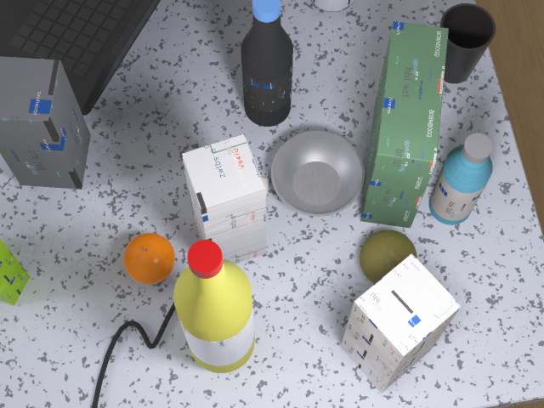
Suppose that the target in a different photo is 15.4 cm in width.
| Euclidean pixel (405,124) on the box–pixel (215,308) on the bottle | 28.1 cm |
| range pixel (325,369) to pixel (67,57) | 52 cm |
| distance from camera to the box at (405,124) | 96 cm |
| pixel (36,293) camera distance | 109 cm |
